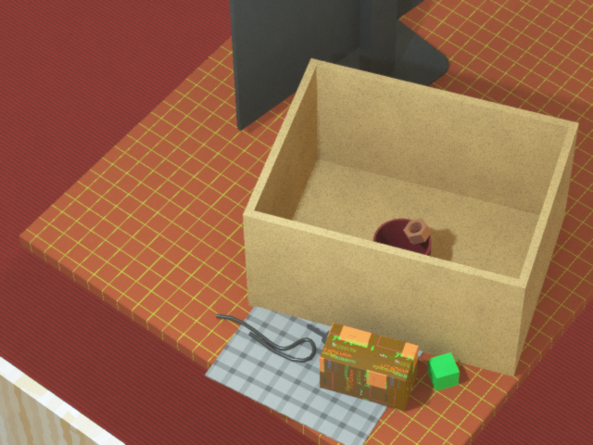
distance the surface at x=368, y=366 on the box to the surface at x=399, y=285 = 0.4 ft
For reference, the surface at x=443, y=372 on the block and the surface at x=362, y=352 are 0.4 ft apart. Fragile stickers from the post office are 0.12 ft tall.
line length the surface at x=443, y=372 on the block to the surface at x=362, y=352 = 0.4 ft
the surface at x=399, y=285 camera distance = 9 ft
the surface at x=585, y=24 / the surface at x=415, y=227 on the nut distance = 1.8 ft
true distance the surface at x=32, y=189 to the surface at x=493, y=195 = 4.9 ft
